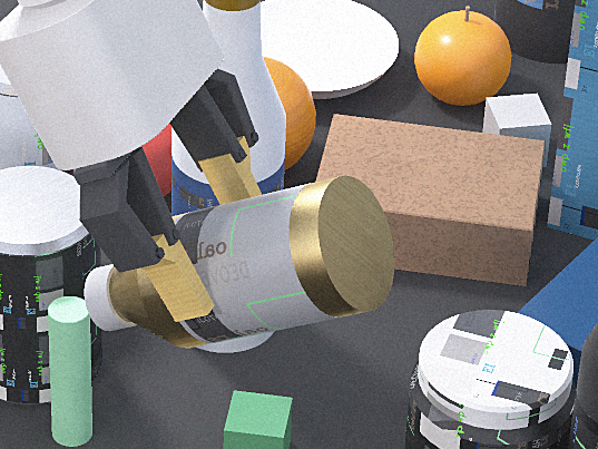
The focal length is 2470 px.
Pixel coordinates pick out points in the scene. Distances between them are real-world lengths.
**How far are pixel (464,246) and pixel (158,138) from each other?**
~0.187 meters.

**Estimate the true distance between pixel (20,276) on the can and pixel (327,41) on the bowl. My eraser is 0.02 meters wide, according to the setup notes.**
~0.397 meters.

